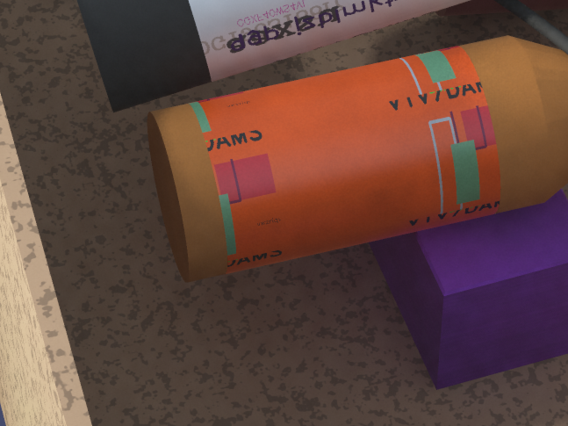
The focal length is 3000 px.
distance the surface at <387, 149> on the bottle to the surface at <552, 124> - 6.5 centimeters
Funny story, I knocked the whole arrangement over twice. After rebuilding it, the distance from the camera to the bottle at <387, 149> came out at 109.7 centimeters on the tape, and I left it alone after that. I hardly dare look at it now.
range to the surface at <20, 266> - 95.3 centimeters
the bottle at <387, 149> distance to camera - 109.7 centimeters
